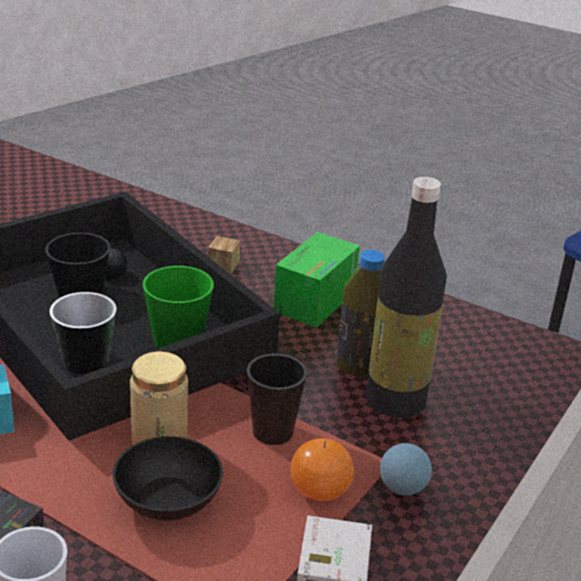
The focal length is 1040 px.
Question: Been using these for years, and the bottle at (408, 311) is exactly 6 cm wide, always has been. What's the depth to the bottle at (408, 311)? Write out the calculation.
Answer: Physical span ≈ 6.0 cm (your figure)
Edge pixels: (378, 293), (442, 301)
Apparent span = √((442 − 378)² + (301 − 293)²) = 64 px
Depth = focal length × physical span / apparent span = 1040 × 6.0 / 64 = 97.5 cm
